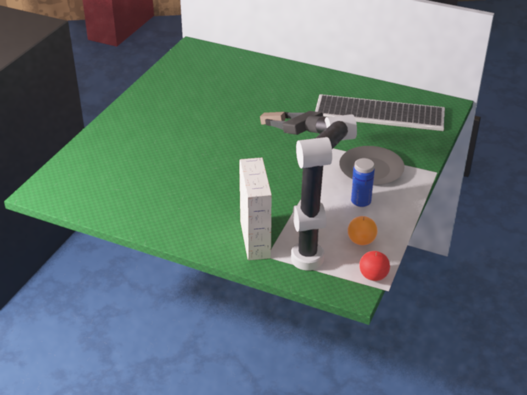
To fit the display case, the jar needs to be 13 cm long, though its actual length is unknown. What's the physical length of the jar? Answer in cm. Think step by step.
Depth ≈ 249.4 cm
Endpoints: (360, 206), (365, 158)
Span in the image = √((365 - 360)² + (206 - 158)²) = 48 px
Focal length ≈ 850 px
Physical span = depth × span in the image / focal length = 249.4 × 48 / 850 = 14.1 cm
